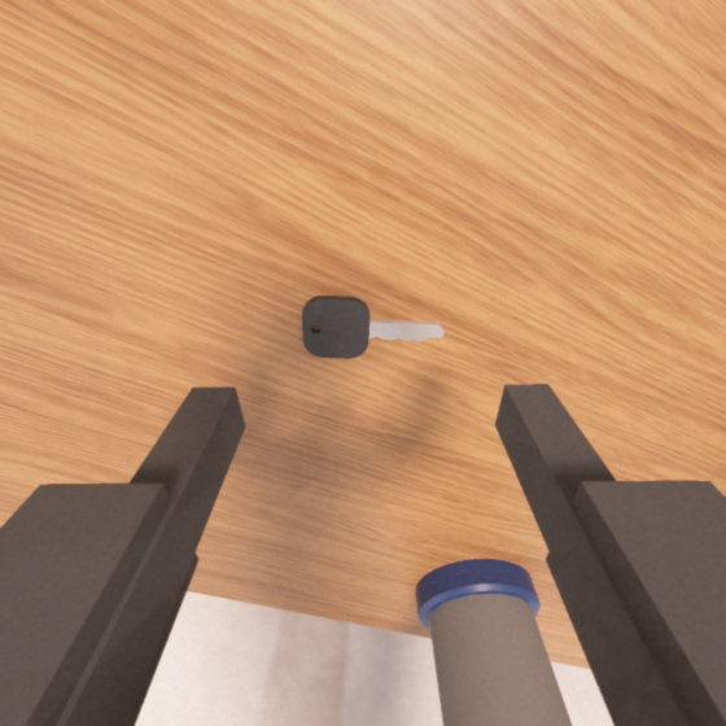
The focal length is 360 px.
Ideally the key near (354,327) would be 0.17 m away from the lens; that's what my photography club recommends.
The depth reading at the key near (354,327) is 0.15 m.
